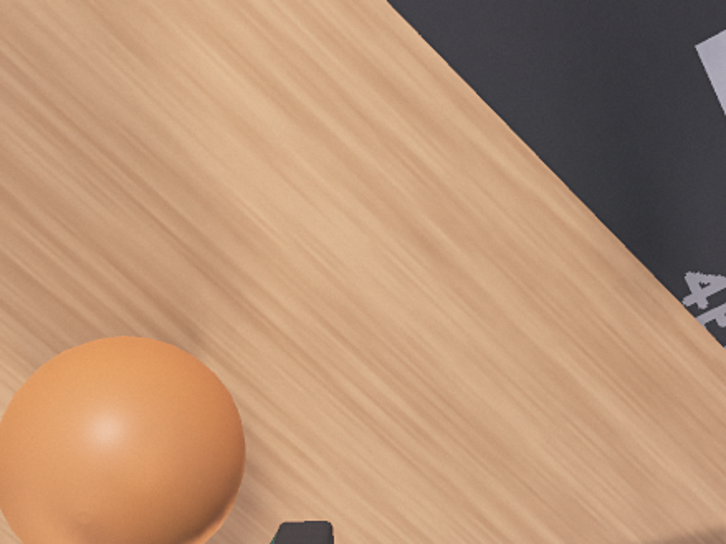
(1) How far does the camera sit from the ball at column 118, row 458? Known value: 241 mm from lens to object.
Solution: 241 mm
